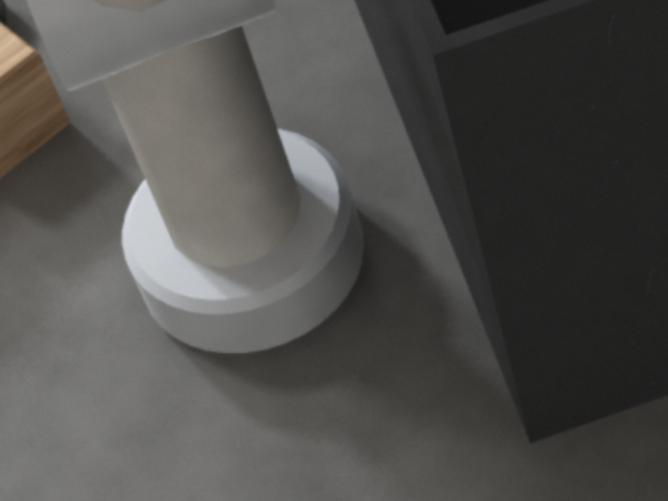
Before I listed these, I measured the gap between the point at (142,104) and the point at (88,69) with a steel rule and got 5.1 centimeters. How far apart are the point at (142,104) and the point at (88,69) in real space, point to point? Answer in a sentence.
As the crow flies, the point at (142,104) to the point at (88,69) is 5.1 centimeters.

